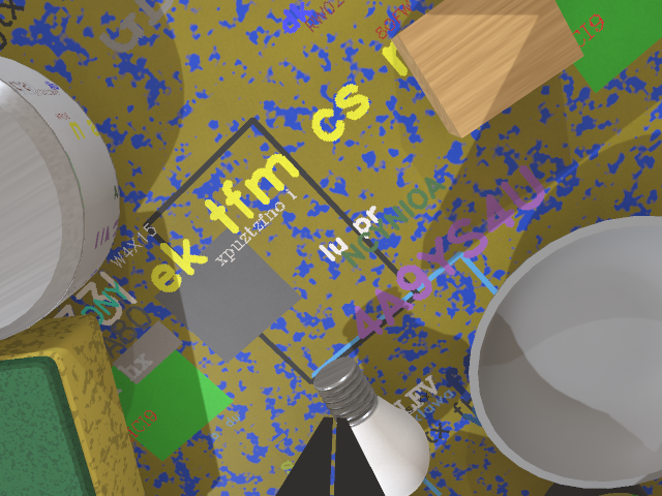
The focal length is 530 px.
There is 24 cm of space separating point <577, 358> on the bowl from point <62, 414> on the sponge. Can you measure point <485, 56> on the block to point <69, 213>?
17.1 cm

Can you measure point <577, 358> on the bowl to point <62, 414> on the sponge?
24 cm

